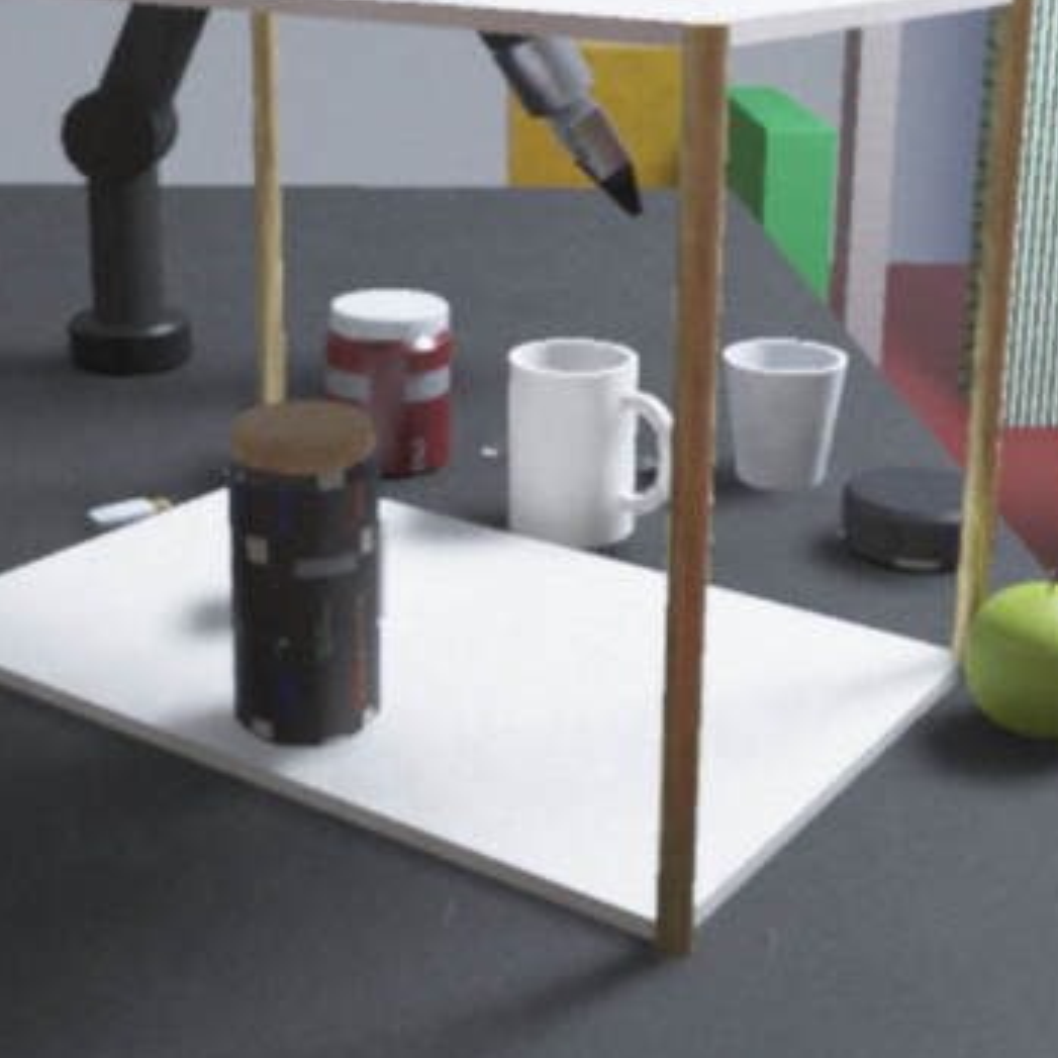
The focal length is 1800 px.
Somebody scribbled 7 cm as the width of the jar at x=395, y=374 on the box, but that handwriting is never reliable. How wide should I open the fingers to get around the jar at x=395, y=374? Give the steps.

Depth ≈ 109.2 cm
Endpoints: (328, 385), (450, 385)
Apparent span = 450 − 328 = 122 px
True span = depth × apparent span / focal length = 109.2 × 122 / 1800 = 7.4 cm
